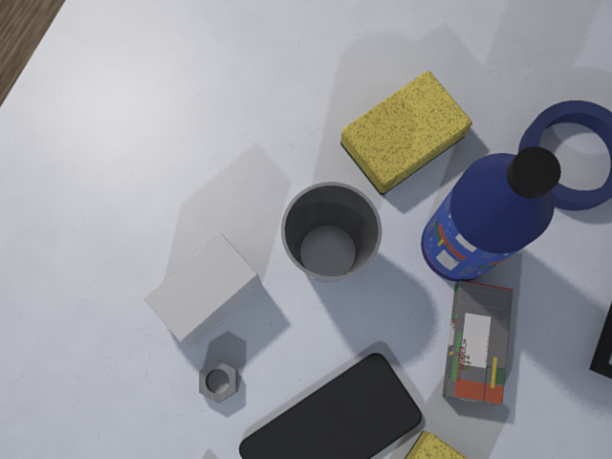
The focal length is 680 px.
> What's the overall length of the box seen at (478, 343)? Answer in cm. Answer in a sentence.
The true length of the box seen at (478, 343), not its pixel size, is 10.1 cm.
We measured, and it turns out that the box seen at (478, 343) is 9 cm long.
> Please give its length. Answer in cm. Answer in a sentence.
The overall length of the box seen at (478, 343) works out to 9 cm.
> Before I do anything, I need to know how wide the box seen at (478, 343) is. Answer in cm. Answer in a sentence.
For the box seen at (478, 343), the width is 4.5 cm.
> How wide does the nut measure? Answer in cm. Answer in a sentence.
For the nut, the width is 2.9 cm.
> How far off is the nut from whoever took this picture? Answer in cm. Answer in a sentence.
Seen from the camera, the nut lies at a depth of 52.4 cm.
